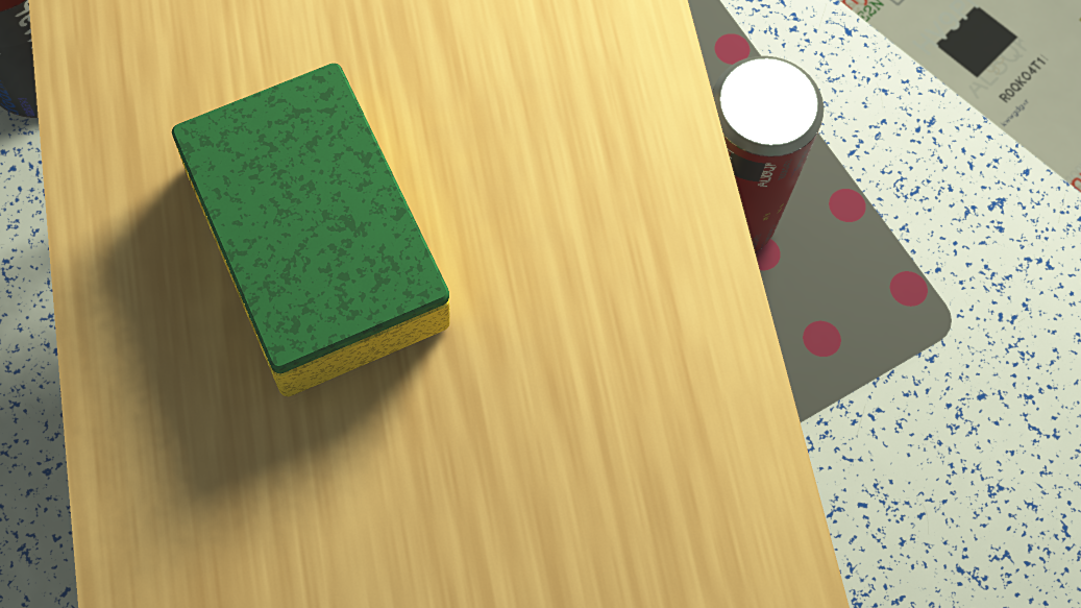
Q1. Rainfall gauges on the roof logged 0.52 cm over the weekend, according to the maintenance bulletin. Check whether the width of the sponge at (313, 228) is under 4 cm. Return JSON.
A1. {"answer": false}

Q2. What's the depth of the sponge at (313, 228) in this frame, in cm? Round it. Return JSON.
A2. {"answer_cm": 56}

